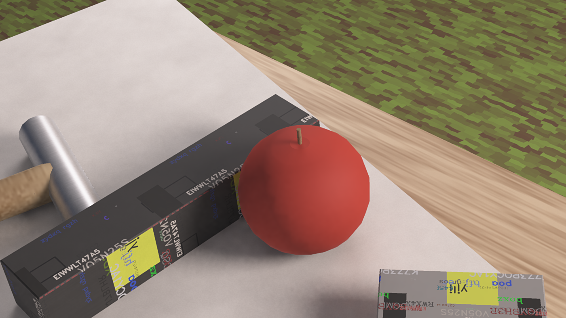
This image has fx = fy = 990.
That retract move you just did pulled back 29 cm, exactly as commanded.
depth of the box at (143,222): 56.8 cm
